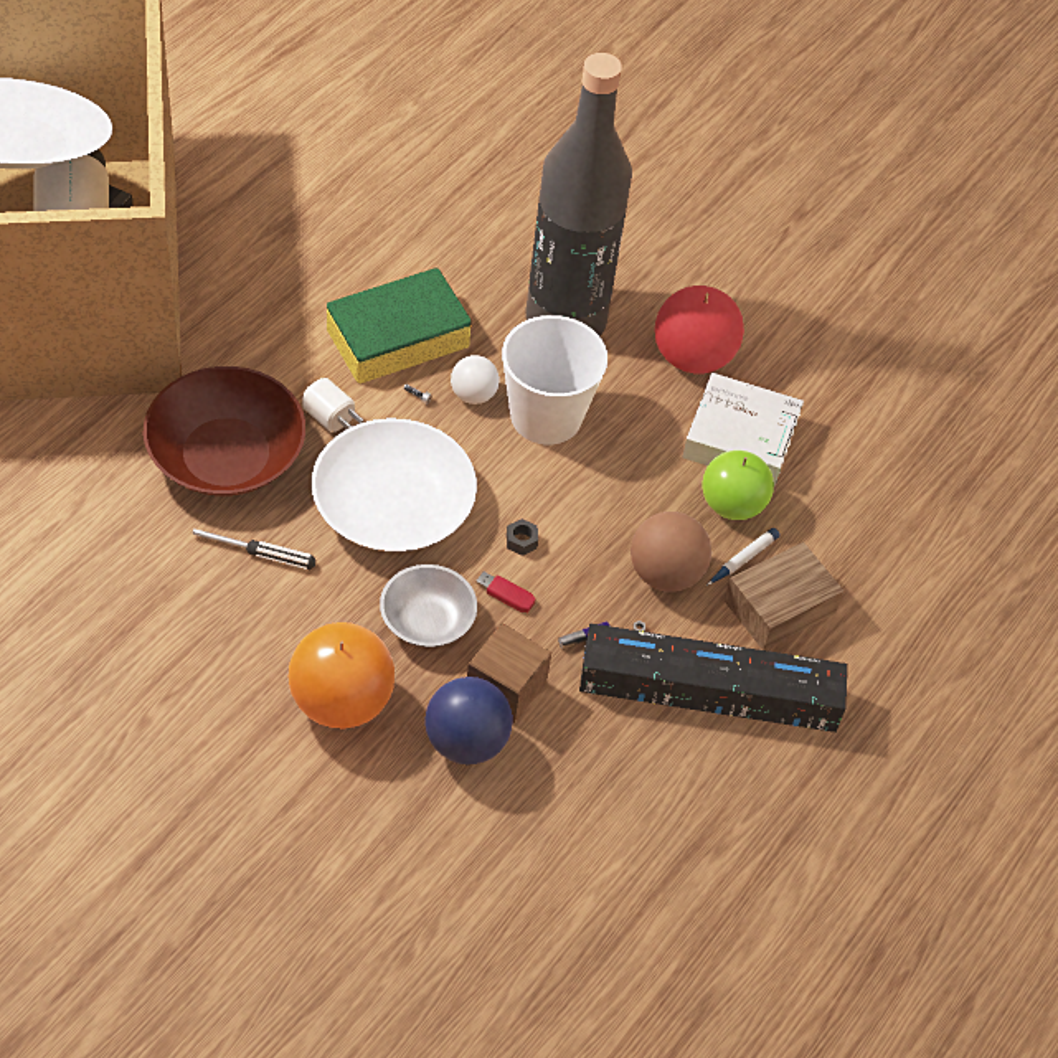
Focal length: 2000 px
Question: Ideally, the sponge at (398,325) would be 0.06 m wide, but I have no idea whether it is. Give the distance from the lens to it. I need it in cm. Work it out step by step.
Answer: True size ≈ 7.9 cm
Edges: (385, 285), (412, 365)
Apparent size = √((412 - 385)² + (365 - 285)²) = 84 px
Distance from the camera = focal length × true size / apparent size = 2000 × 7.9 / 84 = 188.1 cm
